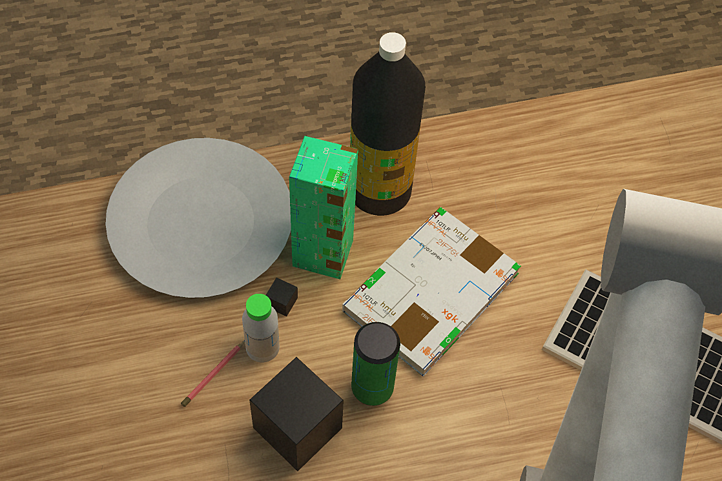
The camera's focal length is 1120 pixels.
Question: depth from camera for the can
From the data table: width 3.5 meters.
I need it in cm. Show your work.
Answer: 3.5 meters can't be right, so I'll go by the picture.
True size ≈ 5.1 cm
Edges: (352, 362), (396, 365)
Apparent size = √((396 - 352)² + (365 - 362)²) = 44 px
Distance = focal length × true size / apparent size = 1120 × 5.1 / 44 = 129.8 cm
